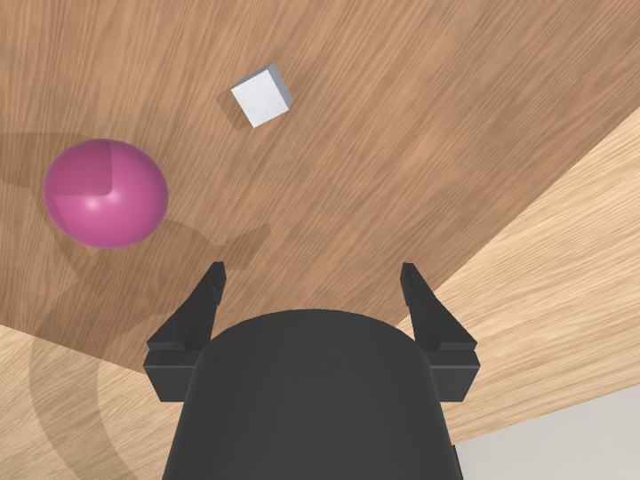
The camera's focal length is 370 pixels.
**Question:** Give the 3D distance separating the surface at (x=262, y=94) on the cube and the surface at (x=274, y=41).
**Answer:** around 0.033 meters

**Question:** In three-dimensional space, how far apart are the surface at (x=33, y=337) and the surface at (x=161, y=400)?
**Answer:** around 0.34 meters

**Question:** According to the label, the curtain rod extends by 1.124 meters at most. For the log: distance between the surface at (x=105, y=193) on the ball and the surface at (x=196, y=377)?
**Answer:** around 0.146 meters

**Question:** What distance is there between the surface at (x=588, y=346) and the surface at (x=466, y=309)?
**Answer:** around 0.13 meters

